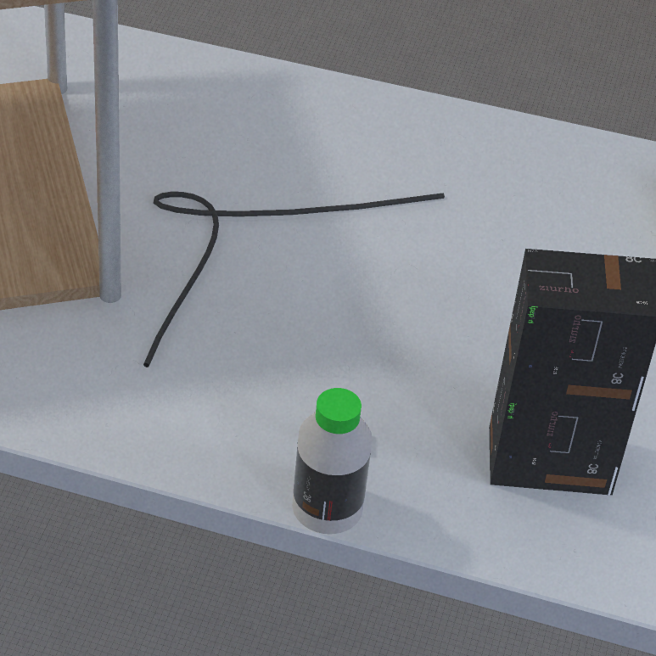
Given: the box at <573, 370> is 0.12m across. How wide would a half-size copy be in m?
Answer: 0.06m.
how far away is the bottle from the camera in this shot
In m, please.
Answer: 1.58m.
